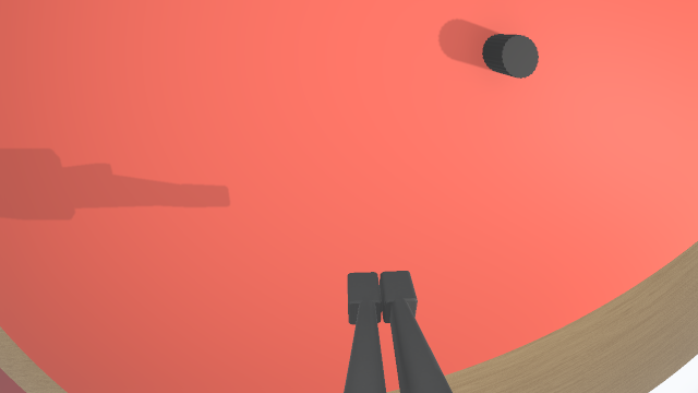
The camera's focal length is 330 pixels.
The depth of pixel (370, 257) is 17.4 cm.
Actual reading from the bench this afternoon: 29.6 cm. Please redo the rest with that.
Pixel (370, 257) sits 29.6 cm from the camera.
